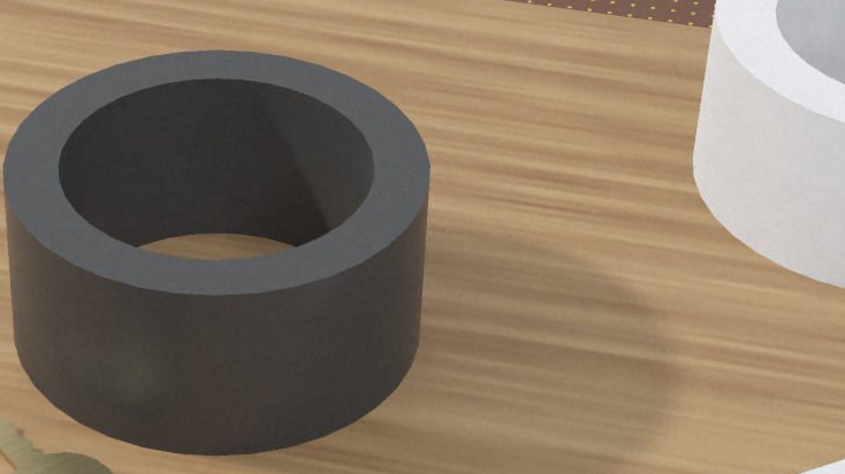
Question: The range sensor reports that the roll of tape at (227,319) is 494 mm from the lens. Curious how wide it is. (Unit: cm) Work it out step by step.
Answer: Distance ≈ 49.4 cm (from the question)
Edge pixels: (8, 252), (424, 252)
Apparent size = 424 − 8 = 416 px
Focal length ≈ 2530 px
True size = distance × apparent size ÷ focal length = 49.4 × 416 ÷ 2530 = 8.1 cm
